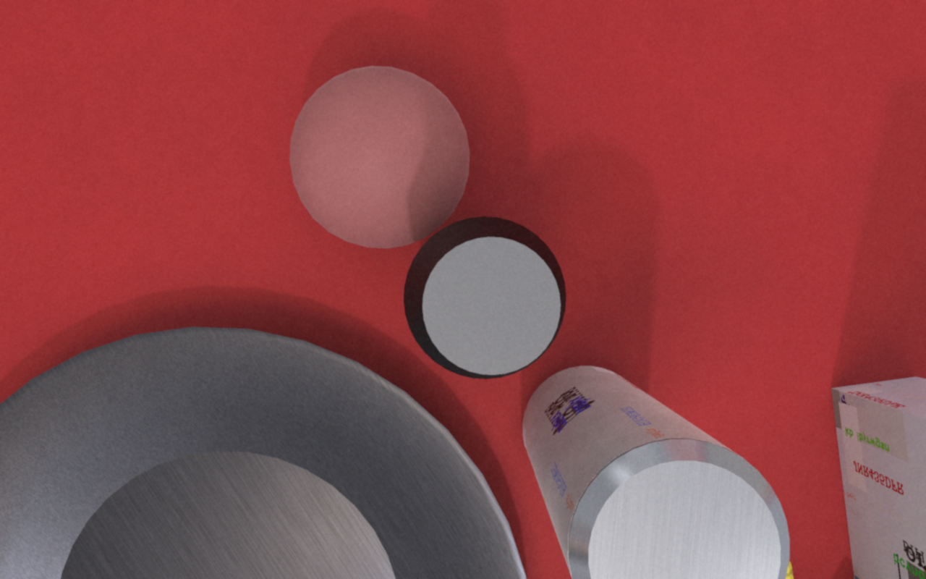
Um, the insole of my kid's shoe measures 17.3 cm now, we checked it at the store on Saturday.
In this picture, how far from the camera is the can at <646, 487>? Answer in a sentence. The range from the camera to the can at <646, 487> is 16 cm.
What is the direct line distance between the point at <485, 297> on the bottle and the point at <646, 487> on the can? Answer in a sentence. From the point at <485, 297> on the bottle to the point at <646, 487> on the can it is 5.9 cm.
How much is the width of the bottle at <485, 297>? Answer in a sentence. Edge to edge, the bottle at <485, 297> spans 4.4 cm.
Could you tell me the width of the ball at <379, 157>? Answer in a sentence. Width-wise, the ball at <379, 157> comes in at 6.2 cm.
